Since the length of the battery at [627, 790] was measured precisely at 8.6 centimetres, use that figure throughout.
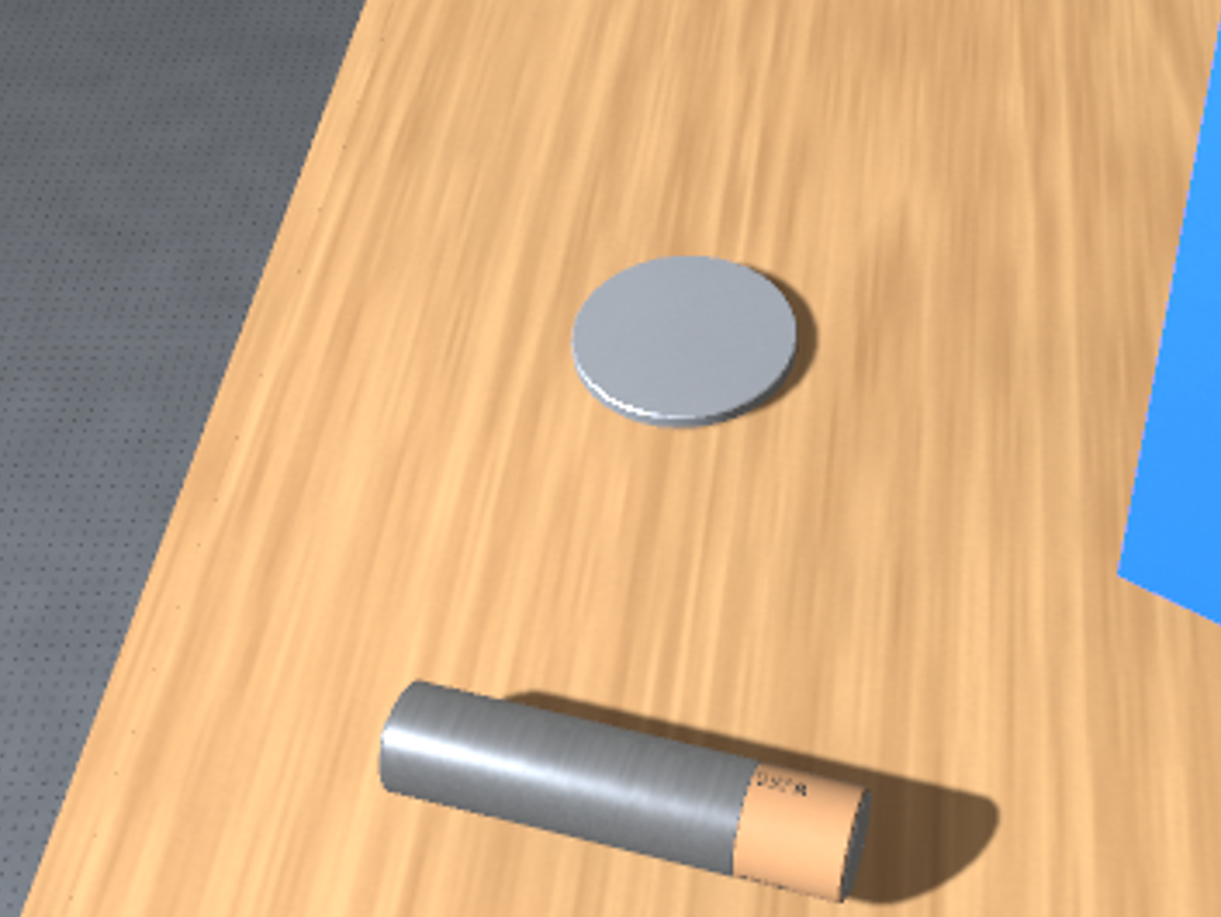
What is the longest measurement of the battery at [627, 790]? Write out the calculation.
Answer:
Real size = 8.6 cm (given)
Answer: 8.6 cm
